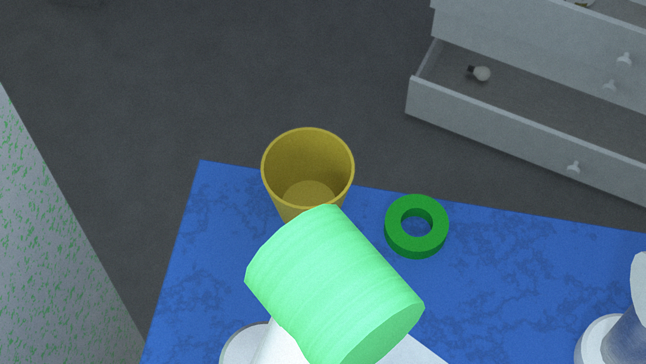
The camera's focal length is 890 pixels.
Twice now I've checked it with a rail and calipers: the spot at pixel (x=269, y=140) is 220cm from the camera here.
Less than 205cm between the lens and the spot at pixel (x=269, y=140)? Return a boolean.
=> false
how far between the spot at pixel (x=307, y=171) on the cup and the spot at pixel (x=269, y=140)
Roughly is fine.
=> approximately 118cm
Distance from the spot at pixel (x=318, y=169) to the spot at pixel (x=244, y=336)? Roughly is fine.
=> approximately 26cm
